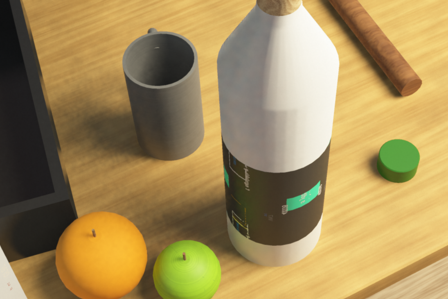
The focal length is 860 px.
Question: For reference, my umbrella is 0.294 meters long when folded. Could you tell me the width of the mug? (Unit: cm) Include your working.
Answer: Depth: about 80.1 cm
Opposite edges: (129, 97), (200, 90)
Size in pixels = sqrt((200 - 129)^2 + (97 - 90)^2) = 71 px
Real size = depth * size in pixels / focal length = 80.1 * 71 / 860 = 6.6 cm
